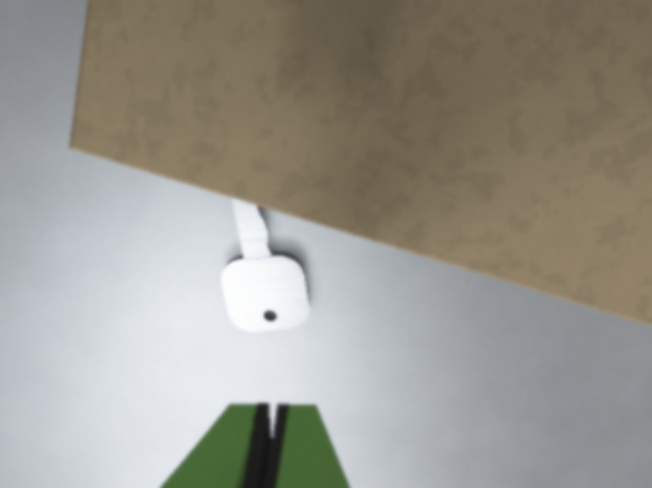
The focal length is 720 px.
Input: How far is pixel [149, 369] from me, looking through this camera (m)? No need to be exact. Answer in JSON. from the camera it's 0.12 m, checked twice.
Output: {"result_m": 0.12}
